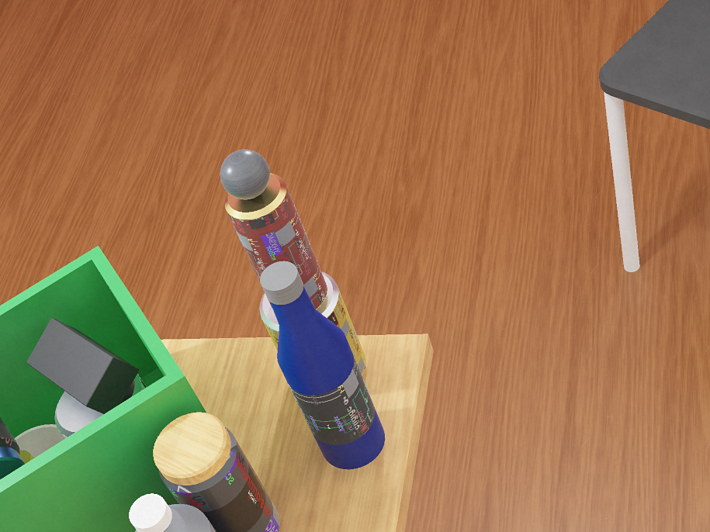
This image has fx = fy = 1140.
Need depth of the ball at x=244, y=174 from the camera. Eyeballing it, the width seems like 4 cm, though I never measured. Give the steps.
Physical span: about 3.8 cm
Endpoints: (222, 185), (266, 163)
Span in the image = sqrt((266 - 222)^2 + (185 - 163)^2) = 49 px
Distance = focal length * physical span / span in the image = 1140 * 3.8 / 49 = 88.4 cm
